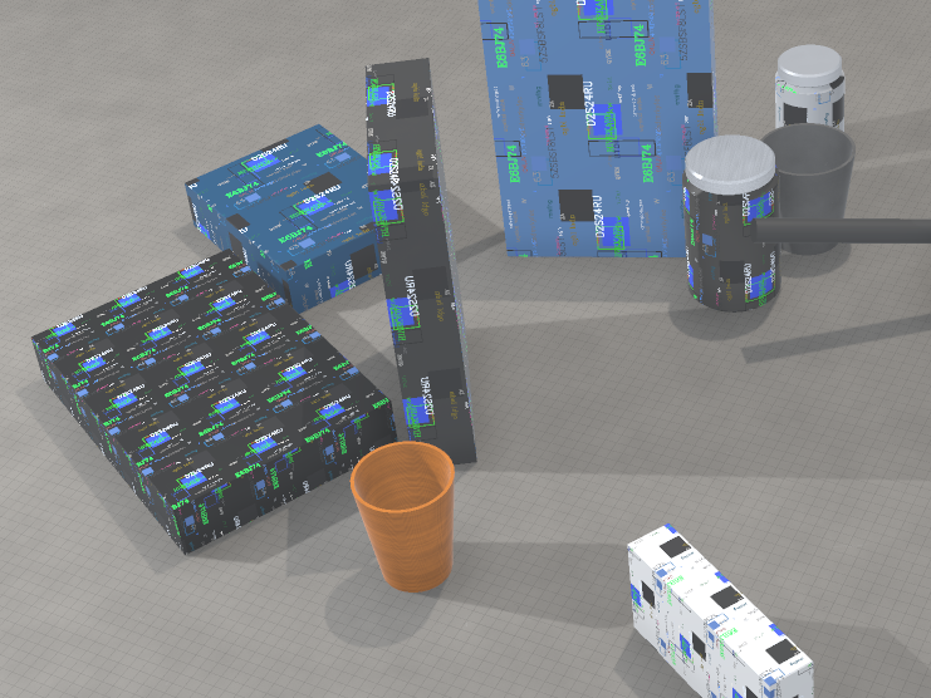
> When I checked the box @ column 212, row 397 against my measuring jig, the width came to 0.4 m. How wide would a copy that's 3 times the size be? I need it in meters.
1.2 m.
